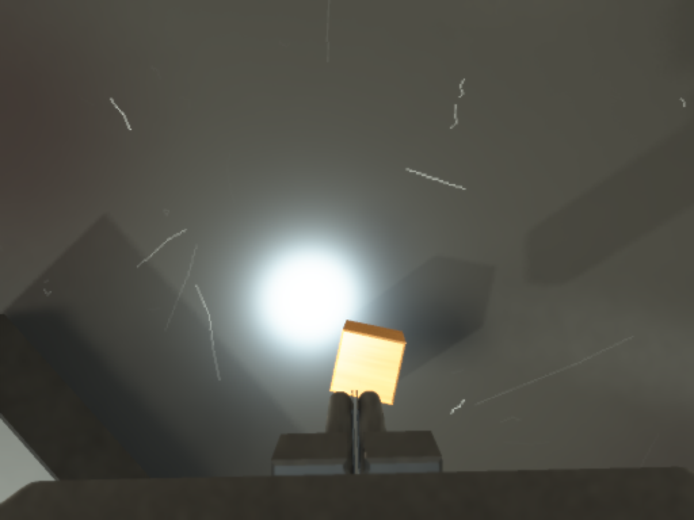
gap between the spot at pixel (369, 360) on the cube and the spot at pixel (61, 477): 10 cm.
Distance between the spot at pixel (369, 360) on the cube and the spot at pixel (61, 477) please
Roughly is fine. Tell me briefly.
It's 10 cm.

